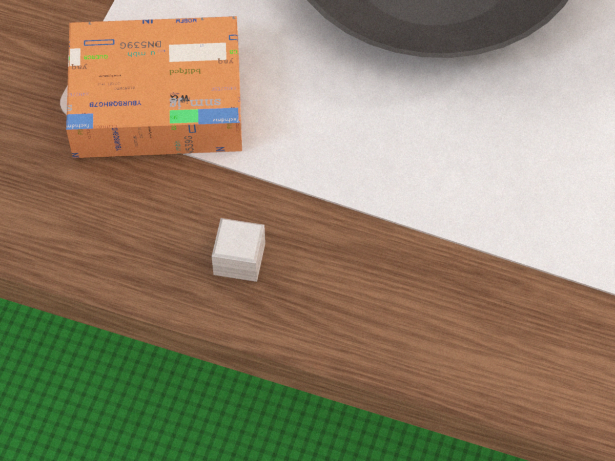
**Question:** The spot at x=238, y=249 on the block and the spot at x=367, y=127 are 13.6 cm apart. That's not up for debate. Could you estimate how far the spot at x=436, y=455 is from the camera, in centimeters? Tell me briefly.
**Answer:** That's 204.9 cm.

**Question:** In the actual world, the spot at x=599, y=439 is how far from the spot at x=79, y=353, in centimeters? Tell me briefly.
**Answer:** I get 128.5 cm.

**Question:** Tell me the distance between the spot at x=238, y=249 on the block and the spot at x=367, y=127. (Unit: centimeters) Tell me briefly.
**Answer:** Straight line: 13.6 cm.

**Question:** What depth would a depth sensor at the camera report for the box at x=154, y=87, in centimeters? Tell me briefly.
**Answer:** 100.7 cm from the camera.

